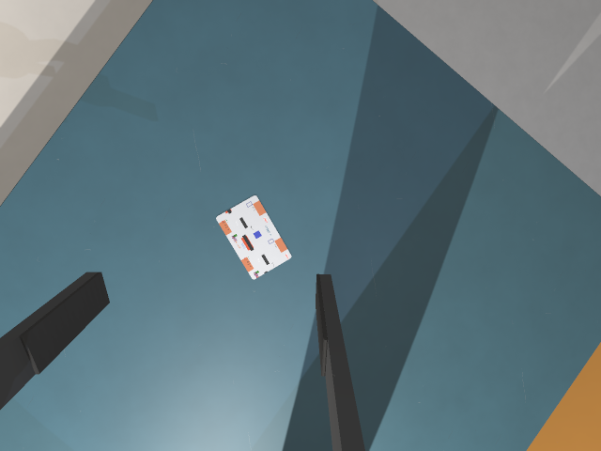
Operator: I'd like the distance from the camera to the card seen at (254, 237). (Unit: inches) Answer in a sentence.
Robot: The depth of the card seen at (254, 237) is 13.4 in.
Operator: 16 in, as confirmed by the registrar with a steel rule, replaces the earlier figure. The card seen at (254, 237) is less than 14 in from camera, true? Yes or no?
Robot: no
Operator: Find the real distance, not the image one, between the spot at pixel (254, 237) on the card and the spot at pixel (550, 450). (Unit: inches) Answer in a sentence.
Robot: In the real scene, the spot at pixel (254, 237) on the card and the spot at pixel (550, 450) are separated by 24 in, point to point.
